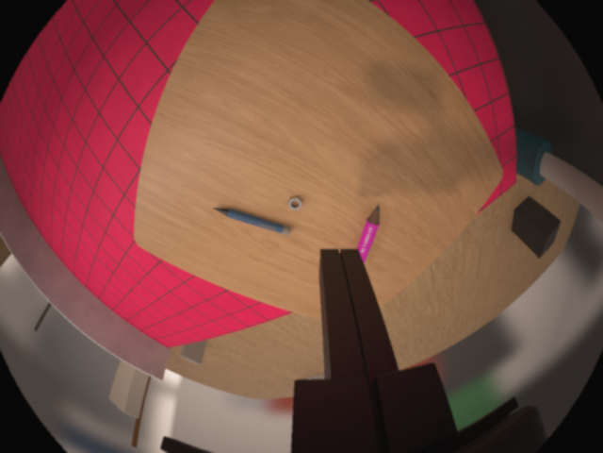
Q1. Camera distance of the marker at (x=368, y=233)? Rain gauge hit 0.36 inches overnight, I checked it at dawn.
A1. 8.5 inches.

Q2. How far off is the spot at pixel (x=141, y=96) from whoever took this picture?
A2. 5.1 inches.

